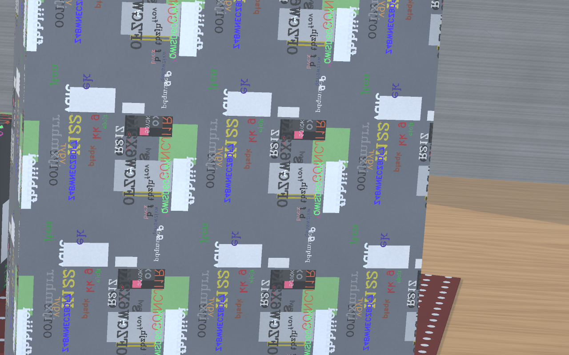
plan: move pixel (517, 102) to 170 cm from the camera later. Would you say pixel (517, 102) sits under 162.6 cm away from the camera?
yep
